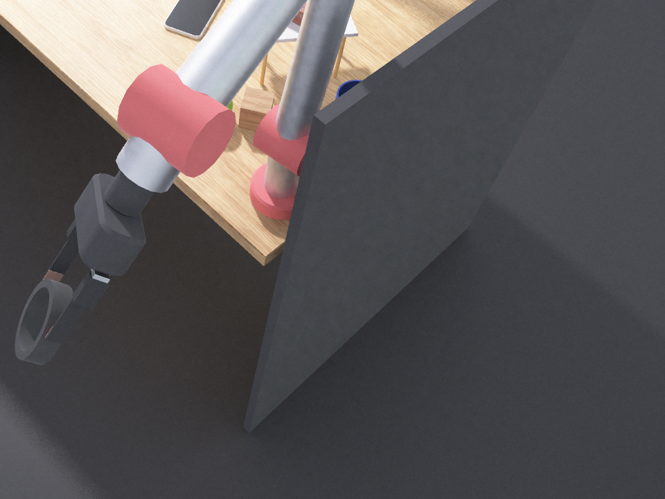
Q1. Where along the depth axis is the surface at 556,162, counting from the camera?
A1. 2558 millimeters.

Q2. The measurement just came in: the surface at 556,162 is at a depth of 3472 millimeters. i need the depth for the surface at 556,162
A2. 3472 millimeters.

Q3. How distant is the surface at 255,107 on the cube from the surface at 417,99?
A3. 488 millimeters.

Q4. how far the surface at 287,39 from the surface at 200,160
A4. 927 millimeters.

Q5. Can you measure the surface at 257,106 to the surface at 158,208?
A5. 1173 millimeters.

